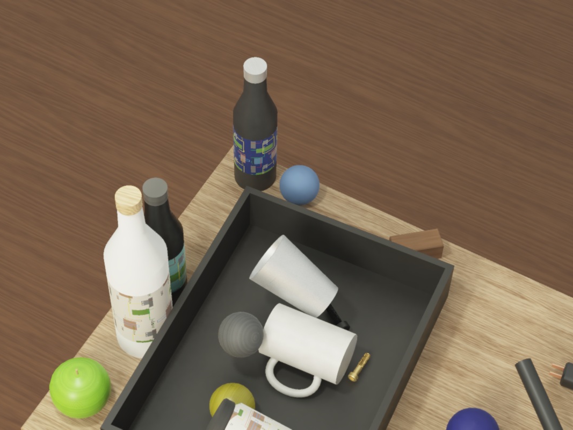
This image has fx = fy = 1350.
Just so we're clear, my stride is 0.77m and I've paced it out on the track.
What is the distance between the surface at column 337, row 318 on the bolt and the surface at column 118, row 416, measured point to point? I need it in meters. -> approx. 0.32m
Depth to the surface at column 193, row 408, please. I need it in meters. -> approx. 1.7m
